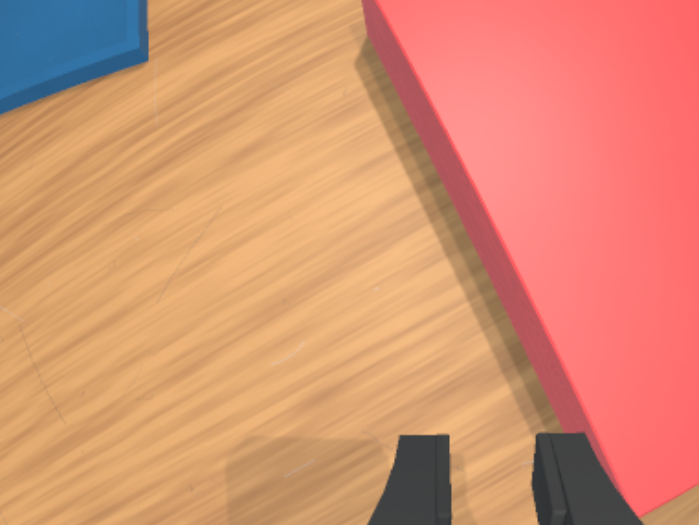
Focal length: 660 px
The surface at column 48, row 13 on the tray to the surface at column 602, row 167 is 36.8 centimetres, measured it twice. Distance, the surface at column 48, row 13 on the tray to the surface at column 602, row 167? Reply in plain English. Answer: It comes to 36.8 centimetres.
